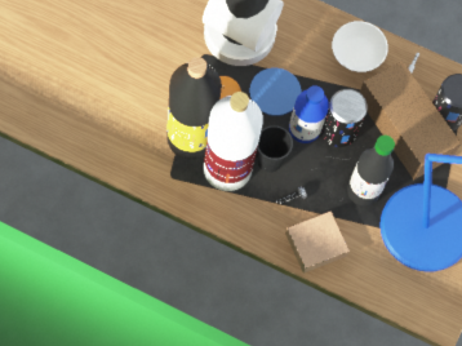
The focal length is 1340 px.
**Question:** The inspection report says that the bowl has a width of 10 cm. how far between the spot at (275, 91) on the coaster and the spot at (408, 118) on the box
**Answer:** 25 cm

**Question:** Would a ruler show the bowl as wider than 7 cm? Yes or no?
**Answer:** Yes

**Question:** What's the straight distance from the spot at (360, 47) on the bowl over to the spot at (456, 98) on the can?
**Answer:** 24 cm

